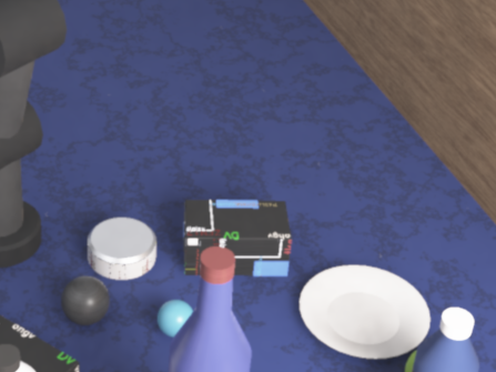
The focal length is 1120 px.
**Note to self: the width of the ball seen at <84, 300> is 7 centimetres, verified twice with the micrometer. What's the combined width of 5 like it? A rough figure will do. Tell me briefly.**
That would be 35 centimetres.

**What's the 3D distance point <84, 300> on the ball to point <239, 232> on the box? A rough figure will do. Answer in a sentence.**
Measured in 3D, the distance from point <84, 300> on the ball to point <239, 232> on the box is 27 centimetres.

